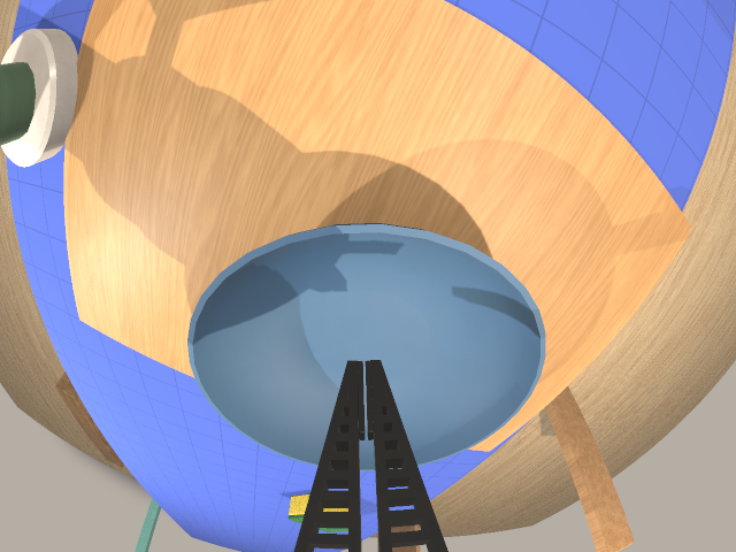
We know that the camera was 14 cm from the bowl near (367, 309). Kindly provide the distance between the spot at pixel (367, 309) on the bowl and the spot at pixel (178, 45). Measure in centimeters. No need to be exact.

Around 14 cm

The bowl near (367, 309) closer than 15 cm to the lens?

Yes

